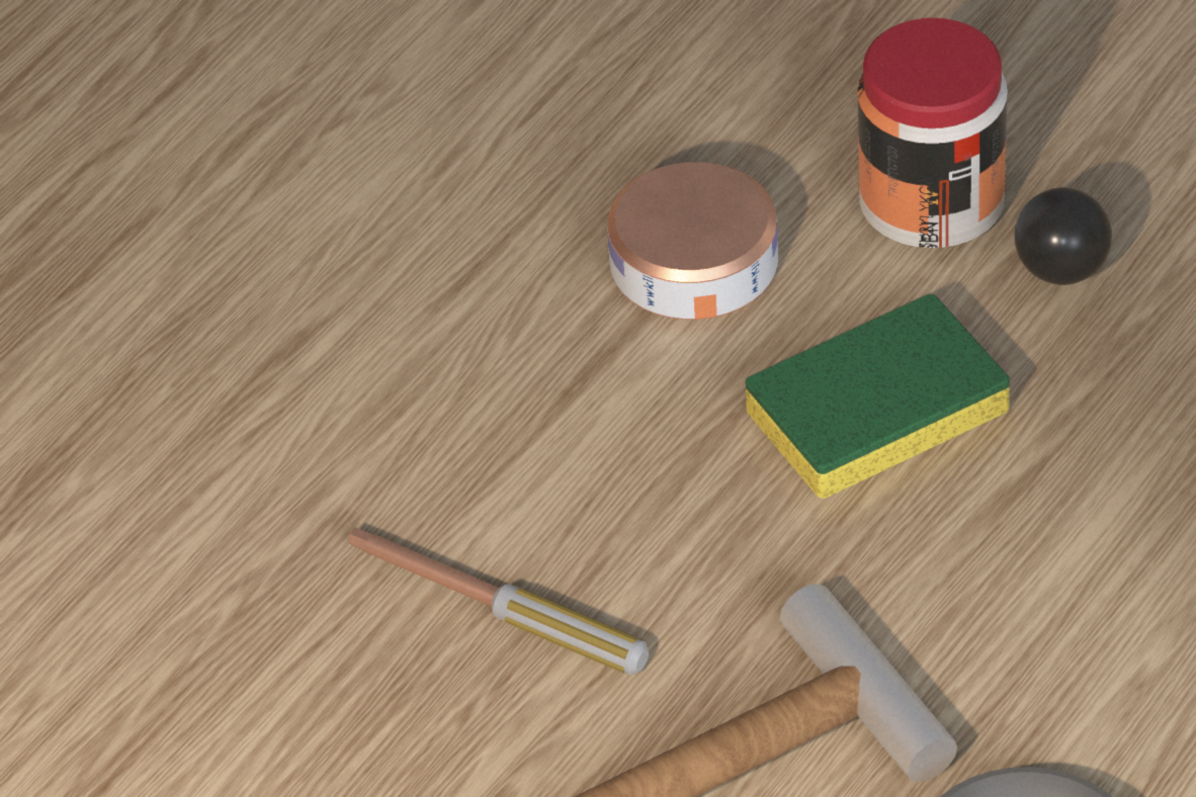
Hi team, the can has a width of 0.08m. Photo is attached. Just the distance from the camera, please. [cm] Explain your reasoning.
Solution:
Real span: about 8.0 cm, as given
Endpoints: (608, 240), (777, 240)
Span in the image = 777 - 608 = 169 px
Focal length: about 4800 px
Distance = focal length * real span / span in the image = 4800 * 8.0 / 169 = 227.2 cm
